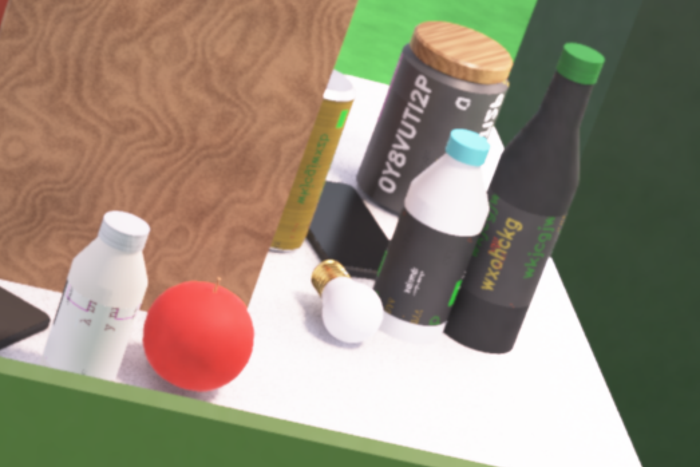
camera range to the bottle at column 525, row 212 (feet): 8.3
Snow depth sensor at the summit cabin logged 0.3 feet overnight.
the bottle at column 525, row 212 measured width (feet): 0.2
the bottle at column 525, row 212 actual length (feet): 0.8
